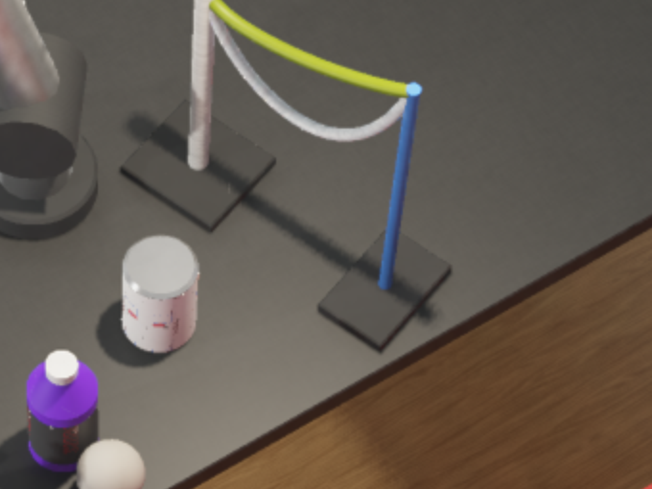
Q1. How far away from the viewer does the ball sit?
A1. Approx. 10 feet.

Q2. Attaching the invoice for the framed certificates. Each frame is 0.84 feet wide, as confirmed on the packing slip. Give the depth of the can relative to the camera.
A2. Approx. 10 feet.

